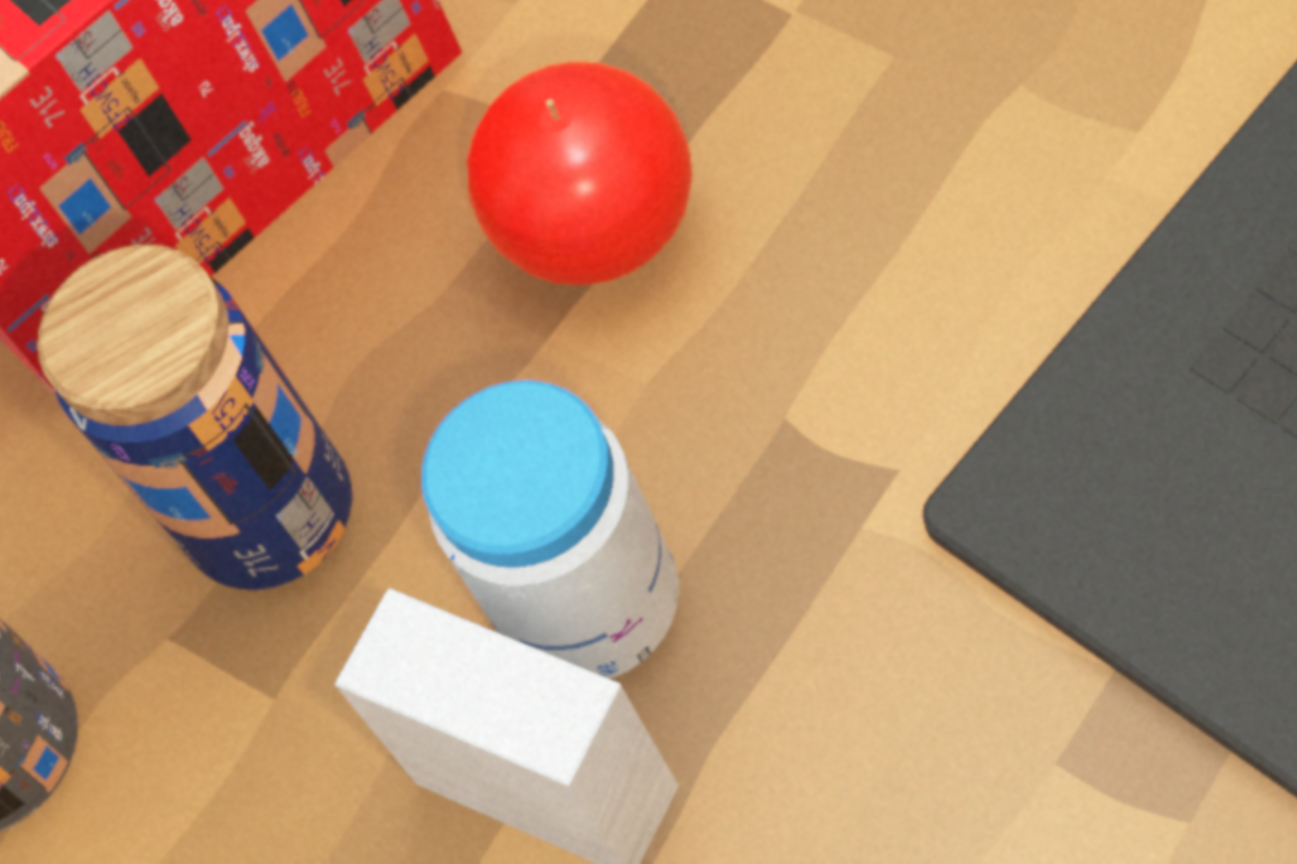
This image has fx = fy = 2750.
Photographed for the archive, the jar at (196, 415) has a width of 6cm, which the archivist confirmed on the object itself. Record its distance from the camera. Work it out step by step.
Real size = 6.0 cm (from the question)
Endpoints: (117, 472), (277, 362)
Size in pixels = sqrt((277 - 117)^2 + (472 - 362)^2) = 194 px
Distance = focal length * real size / size in pixels = 2750 * 6.0 / 194 = 85.1 cm
